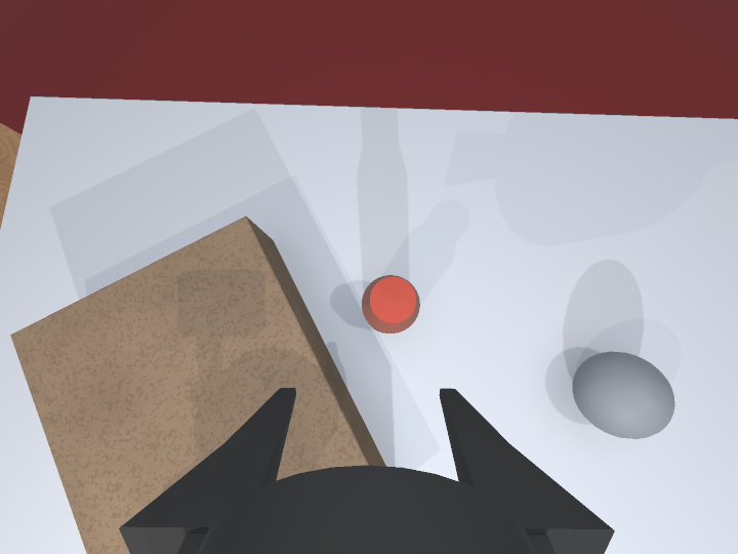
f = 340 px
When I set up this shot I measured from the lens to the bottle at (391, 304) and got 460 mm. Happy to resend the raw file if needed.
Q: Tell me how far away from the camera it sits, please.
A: That's given as 460 mm.
